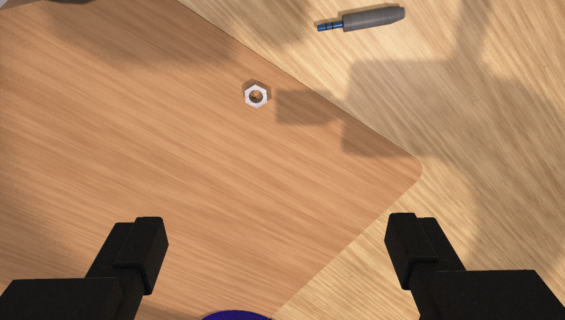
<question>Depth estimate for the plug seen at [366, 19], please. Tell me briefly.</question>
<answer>Estimated at 18.2cm.</answer>
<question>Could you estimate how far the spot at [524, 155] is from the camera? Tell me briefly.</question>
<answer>Maybe 23.6cm.</answer>
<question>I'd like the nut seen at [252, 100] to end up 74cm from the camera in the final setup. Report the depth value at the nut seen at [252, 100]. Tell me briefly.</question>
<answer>Roughly 21cm.</answer>
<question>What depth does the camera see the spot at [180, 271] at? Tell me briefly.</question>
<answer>About 29.7cm from the camera.</answer>
